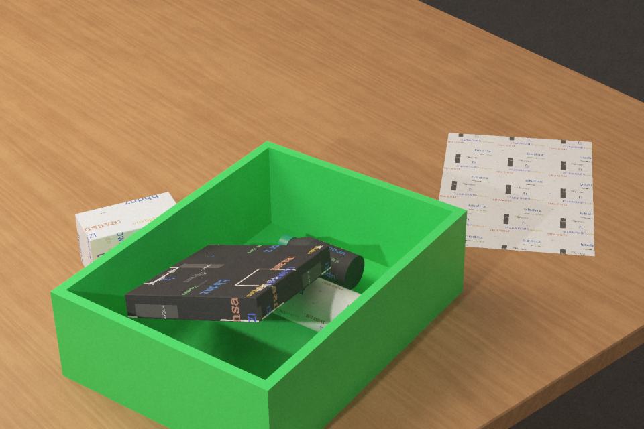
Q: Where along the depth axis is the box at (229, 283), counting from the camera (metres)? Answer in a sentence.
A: The box at (229, 283) sits about 1.49m away.
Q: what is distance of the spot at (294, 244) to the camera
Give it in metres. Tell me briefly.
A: Maybe 1.72m.
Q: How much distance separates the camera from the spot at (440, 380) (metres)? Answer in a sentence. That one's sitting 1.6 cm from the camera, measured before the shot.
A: 1.6 cm can't be right. It looks like about 1.55m.
